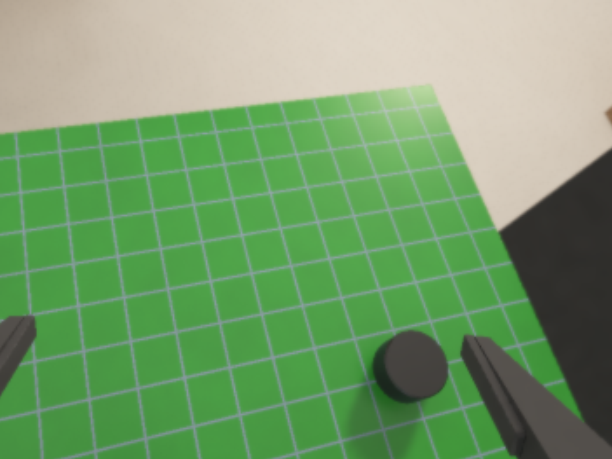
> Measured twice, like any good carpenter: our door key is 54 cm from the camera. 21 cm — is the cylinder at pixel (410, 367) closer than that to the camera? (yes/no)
No
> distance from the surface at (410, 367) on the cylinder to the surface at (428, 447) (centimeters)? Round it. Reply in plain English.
That's roughly 4 cm.
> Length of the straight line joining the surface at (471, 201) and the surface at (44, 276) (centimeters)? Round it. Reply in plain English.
It comes to 27 cm.
